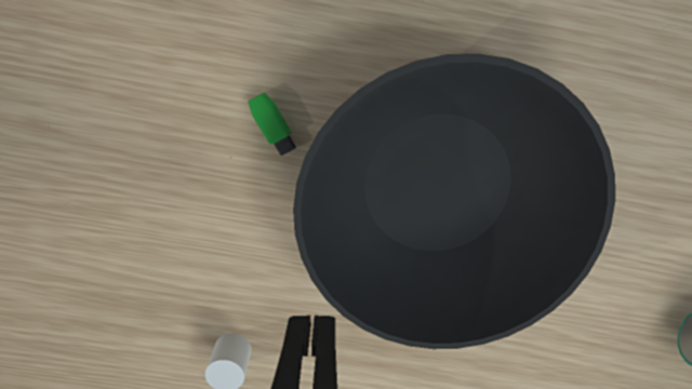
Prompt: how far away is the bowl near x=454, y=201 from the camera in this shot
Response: About 0.241 m

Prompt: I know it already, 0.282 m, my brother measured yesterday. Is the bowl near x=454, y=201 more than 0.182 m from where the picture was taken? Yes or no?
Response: Yes

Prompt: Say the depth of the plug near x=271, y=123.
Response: About 0.262 m

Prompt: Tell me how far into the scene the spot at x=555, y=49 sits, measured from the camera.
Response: About 0.257 m

